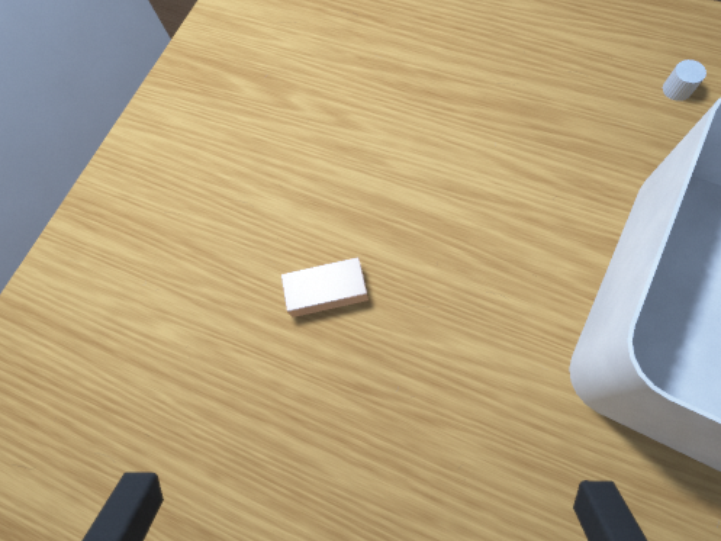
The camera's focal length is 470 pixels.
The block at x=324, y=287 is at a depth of 32.9 cm.
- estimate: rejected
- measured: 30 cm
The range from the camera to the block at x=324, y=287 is 30 cm.
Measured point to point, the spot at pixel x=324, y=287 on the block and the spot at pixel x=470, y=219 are 11.2 cm apart.
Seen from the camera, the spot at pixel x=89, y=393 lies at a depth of 30.6 cm.
